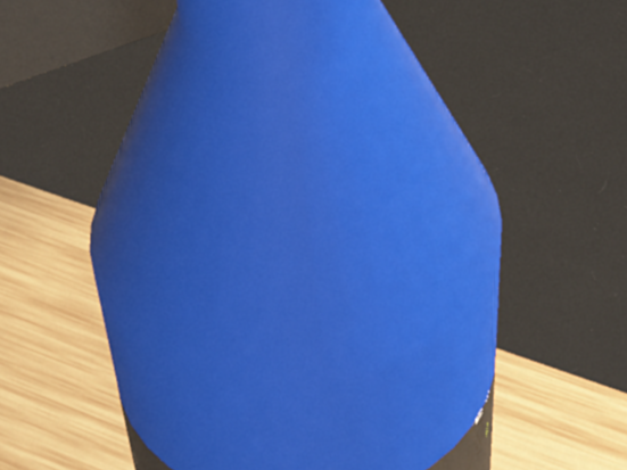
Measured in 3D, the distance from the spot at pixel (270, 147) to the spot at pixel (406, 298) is 1.5 inches.
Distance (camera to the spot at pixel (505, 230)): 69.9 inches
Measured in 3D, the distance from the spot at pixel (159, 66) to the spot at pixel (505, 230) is 59 inches.
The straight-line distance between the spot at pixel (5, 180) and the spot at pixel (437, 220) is 13.9 inches.
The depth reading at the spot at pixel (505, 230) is 69.9 inches.
